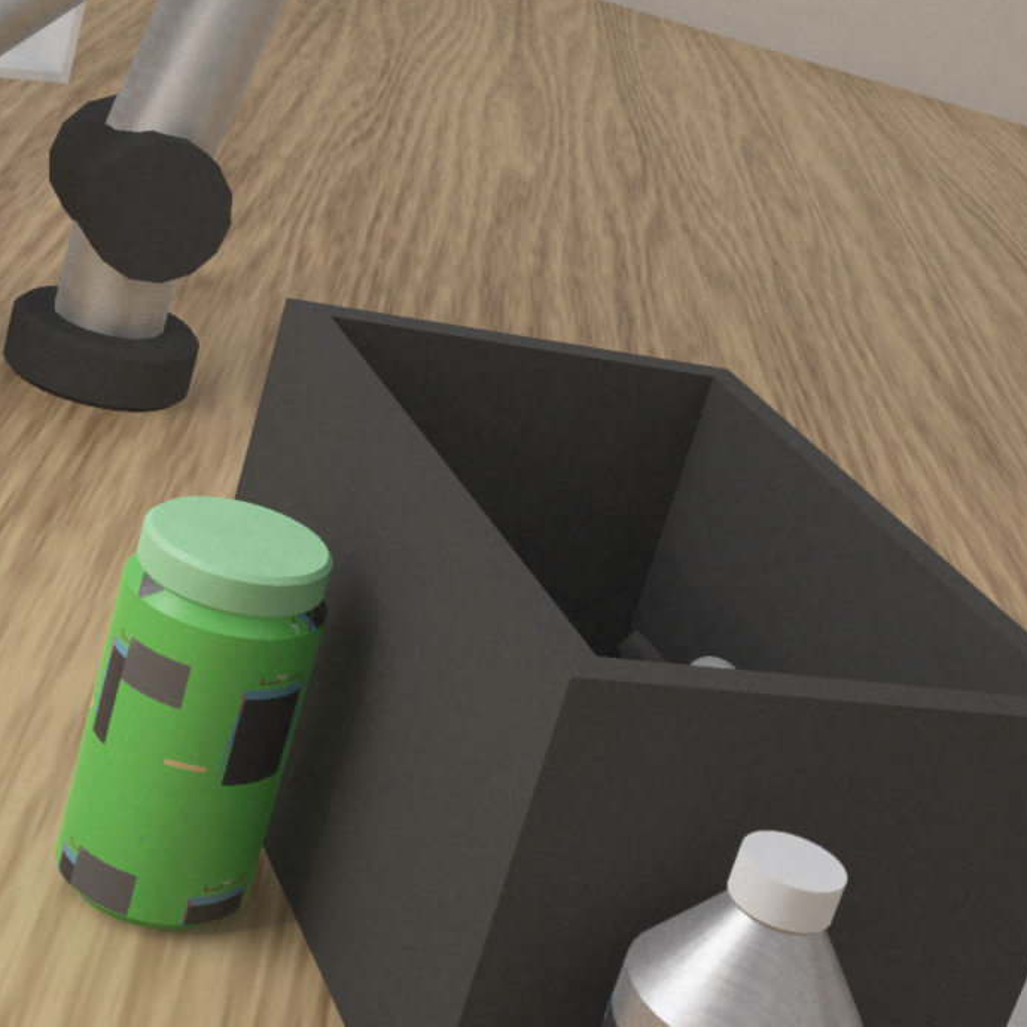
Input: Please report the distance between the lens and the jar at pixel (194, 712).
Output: Looks like 711 mm.
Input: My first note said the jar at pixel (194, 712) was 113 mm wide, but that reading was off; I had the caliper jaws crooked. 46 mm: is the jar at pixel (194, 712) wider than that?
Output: yep
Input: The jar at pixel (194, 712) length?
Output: I'd put the jar at pixel (194, 712) at 144 mm.
